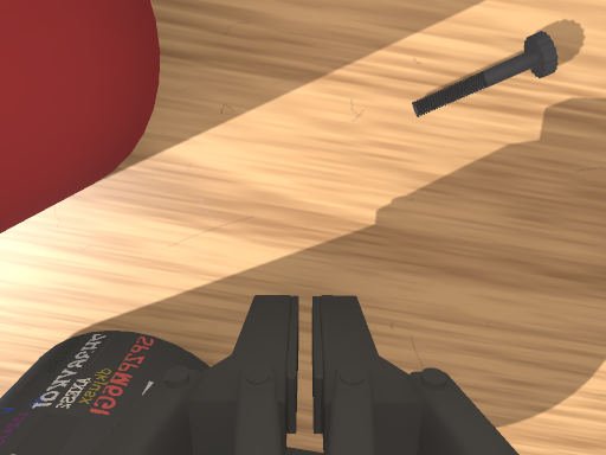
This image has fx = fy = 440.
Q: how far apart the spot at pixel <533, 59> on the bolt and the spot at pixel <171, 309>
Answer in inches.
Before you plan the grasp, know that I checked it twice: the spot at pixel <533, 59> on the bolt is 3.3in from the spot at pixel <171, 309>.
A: 3.3in
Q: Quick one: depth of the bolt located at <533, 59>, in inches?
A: 2.7in
